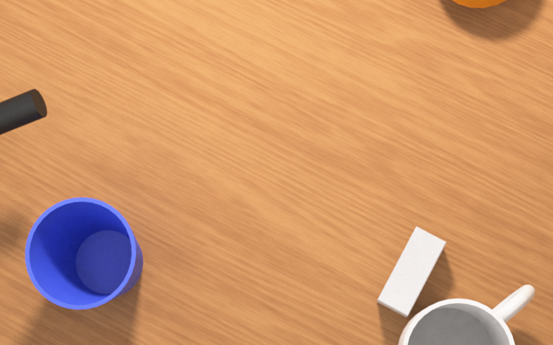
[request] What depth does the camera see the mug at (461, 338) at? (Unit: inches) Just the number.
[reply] 37.7
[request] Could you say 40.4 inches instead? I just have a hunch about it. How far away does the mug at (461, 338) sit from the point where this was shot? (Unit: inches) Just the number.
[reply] 37.7
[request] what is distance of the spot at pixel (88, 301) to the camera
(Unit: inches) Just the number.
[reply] 35.9
